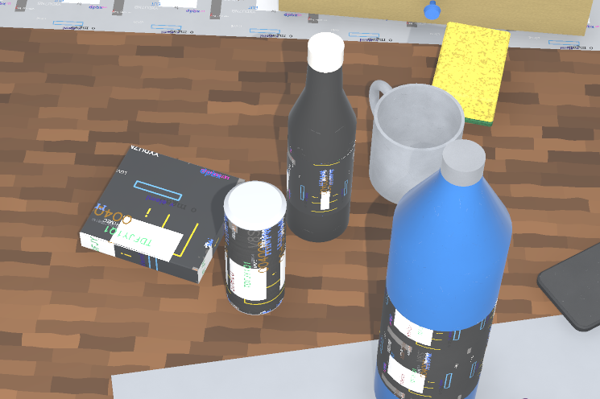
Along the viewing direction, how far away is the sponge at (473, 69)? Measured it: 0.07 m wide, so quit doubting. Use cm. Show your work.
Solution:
Physical size ≈ 7.0 cm (given)
Edges: (436, 66), (501, 80)
Size in pixels = √((501 - 436)² + (80 - 66)²) = 66 px
Focal length ≈ 1450 px
Distance from the camera = focal length · physical size / size in pixels = 1450 · 7.0 / 66 = 153.8 cm
